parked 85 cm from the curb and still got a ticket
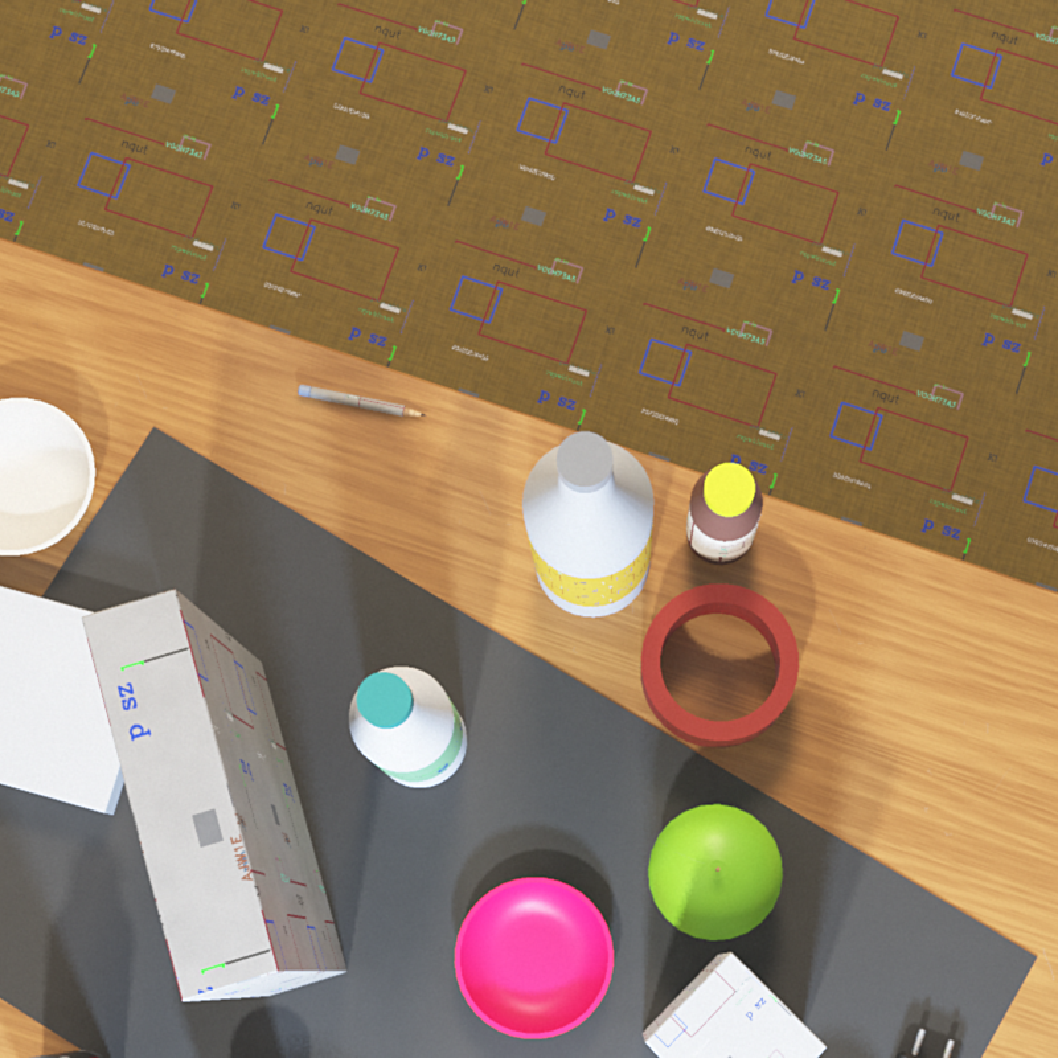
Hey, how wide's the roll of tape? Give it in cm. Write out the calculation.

Depth ≈ 144.9 cm
Opposite edges: (640, 665), (798, 665)
Apparent size = 798 - 640 = 158 px
Focal length ≈ 2300 px
Real size = depth * apparent size / focal length = 144.9 * 158 / 2300 = 10.0 cm
